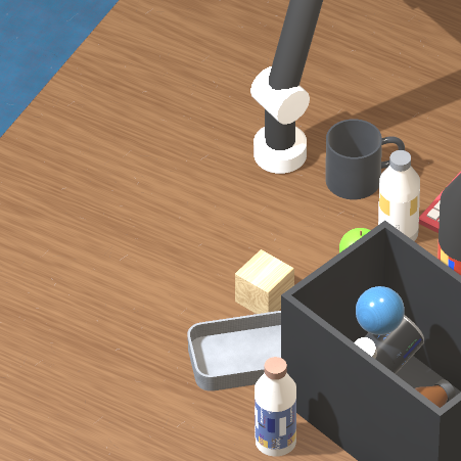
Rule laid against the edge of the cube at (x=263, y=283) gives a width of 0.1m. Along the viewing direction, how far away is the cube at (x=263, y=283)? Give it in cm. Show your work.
Actual span ≈ 10.0 cm, as given
Edge pixels: (239, 270), (280, 294)
Apparent span = sqrt((280 - 239)^2 + (294 - 270)^2) = 48 px
Focal length ≈ 3730 px
Distance from the camera = focal length * actual span / apparent span = 3730 * 10.0 / 48 = 777.1 cm
